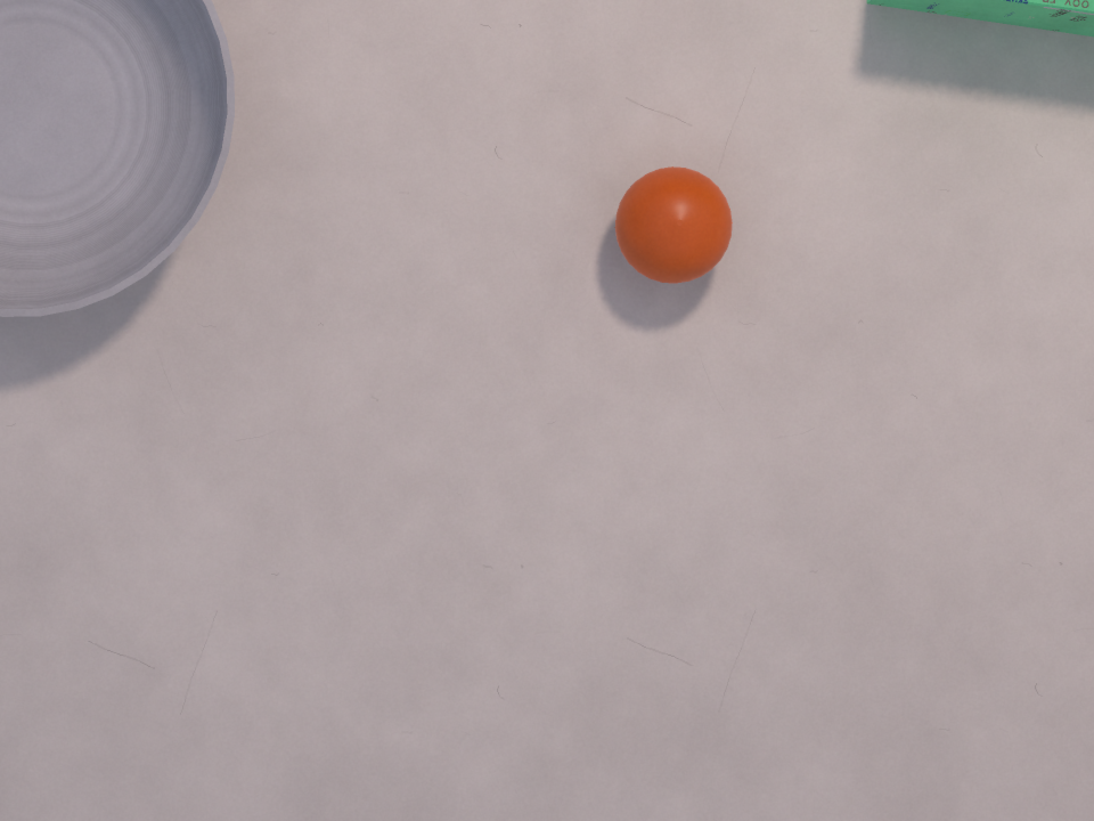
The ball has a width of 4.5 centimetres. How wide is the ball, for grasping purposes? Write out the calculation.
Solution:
True size = 4.5 cm (from the question)
There's nothing to calculate: the width is 4.5 cm.
